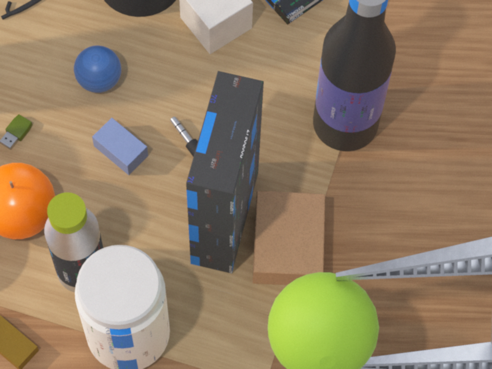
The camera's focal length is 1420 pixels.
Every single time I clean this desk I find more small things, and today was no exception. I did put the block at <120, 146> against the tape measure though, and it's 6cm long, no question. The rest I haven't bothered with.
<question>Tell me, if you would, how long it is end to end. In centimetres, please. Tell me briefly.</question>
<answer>6cm.</answer>
